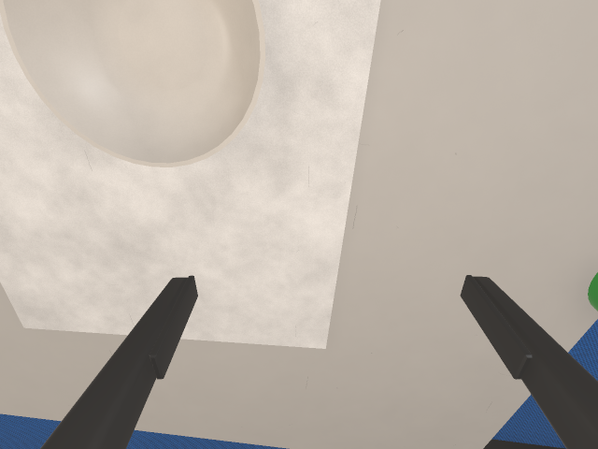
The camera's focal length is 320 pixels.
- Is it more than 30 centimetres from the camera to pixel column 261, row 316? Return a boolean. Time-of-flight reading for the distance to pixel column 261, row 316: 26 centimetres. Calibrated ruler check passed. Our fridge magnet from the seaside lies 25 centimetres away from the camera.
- false
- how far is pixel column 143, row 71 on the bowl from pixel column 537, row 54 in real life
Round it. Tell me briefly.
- 20 centimetres
